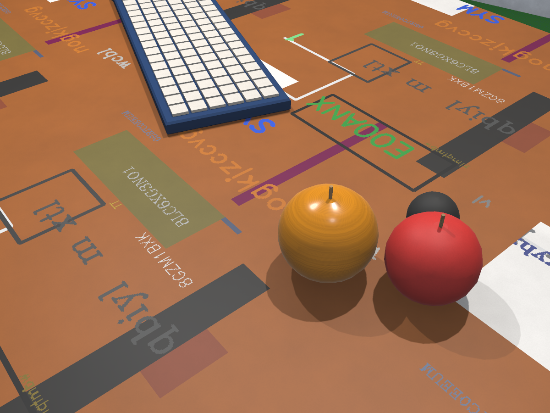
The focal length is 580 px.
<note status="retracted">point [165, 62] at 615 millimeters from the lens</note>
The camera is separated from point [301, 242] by 383 millimeters.
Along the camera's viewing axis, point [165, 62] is 647 millimeters out.
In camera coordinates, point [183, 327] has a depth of 391 millimeters.
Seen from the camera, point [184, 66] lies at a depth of 634 millimeters.
